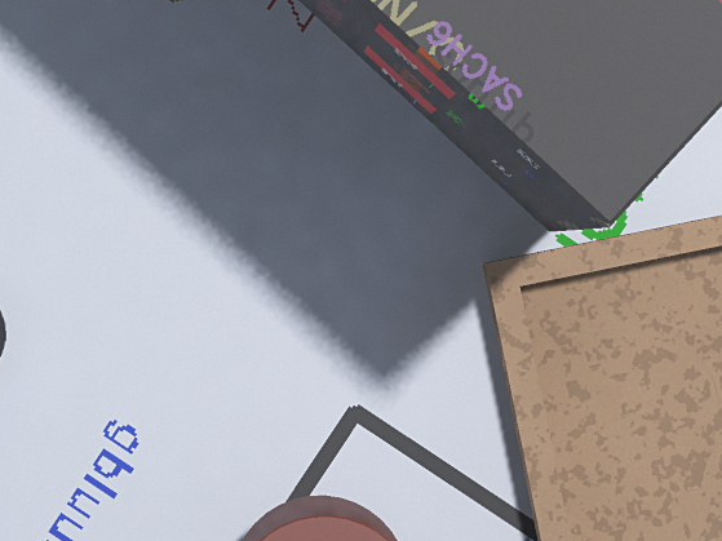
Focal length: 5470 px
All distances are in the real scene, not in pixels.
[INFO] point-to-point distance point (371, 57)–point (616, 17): 169 millimetres
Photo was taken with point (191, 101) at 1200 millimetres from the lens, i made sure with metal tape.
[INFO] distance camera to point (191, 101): 1200 millimetres
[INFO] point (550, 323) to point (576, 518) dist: 43 millimetres
